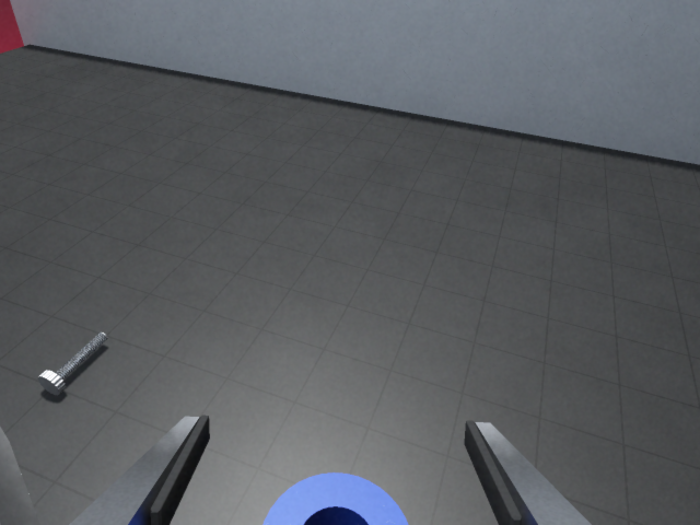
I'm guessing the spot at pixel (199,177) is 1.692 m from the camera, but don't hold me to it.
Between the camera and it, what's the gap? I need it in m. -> 0.473
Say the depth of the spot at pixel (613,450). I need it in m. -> 0.272
